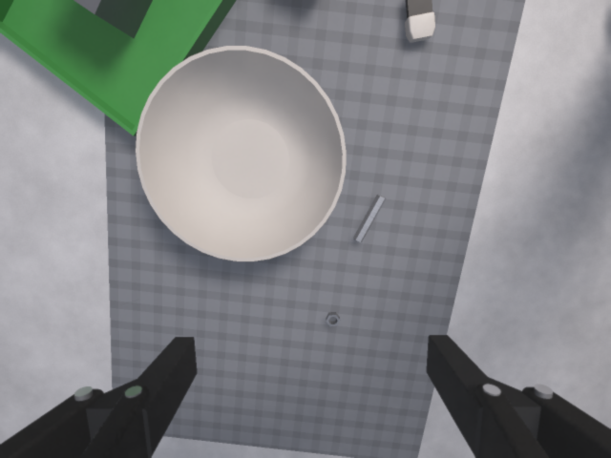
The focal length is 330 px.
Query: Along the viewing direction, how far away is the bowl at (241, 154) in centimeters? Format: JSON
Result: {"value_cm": 31}
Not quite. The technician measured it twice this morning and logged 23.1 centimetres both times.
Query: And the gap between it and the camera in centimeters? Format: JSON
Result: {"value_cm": 23.1}
